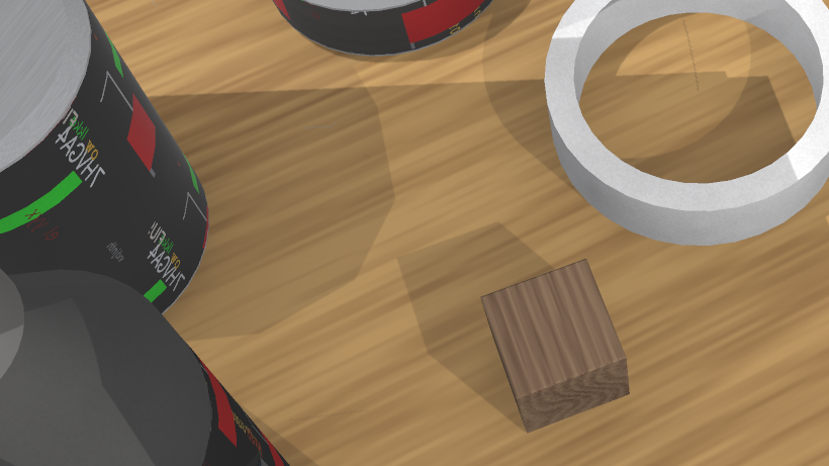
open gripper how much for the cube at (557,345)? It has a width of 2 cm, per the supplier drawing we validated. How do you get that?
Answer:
Actual span = 2.0 cm (as stated)
No estimate is needed, so the answer is 2.0 cm.
